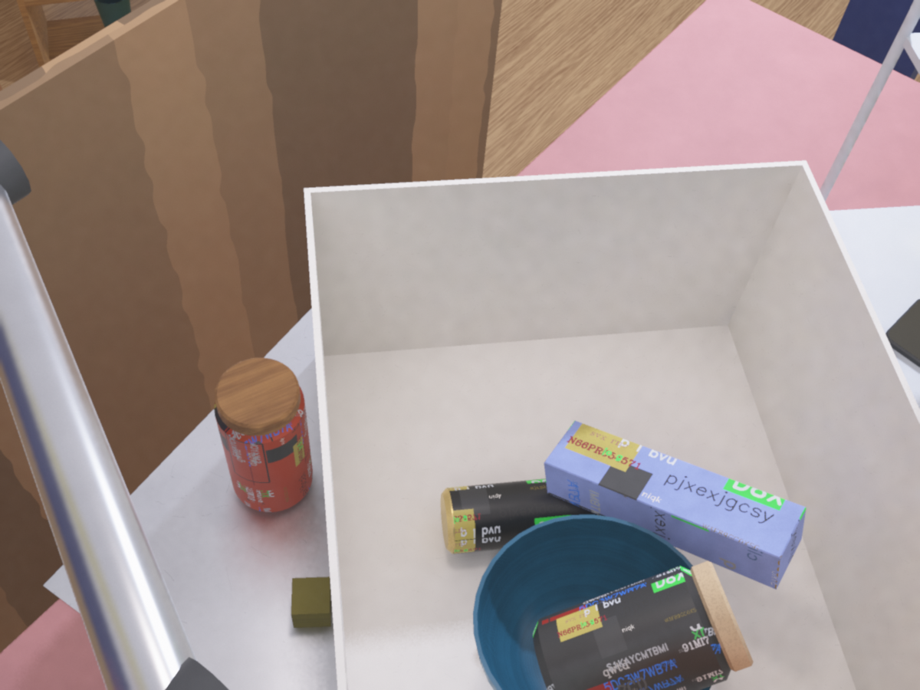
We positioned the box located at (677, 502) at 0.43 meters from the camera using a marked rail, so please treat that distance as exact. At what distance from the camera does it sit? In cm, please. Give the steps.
Distance ~ 43.0 cm (as stated)
No estimate is needed, so the answer is 43.0 cm.
